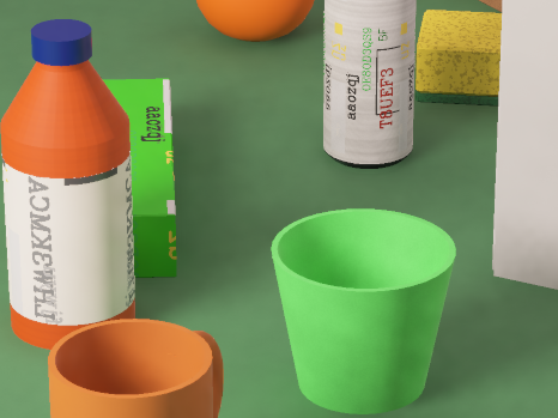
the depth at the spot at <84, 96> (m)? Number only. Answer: 1.33
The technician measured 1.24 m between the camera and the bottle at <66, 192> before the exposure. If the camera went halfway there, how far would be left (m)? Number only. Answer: 0.62
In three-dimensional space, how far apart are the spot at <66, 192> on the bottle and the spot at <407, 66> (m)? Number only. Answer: 0.27
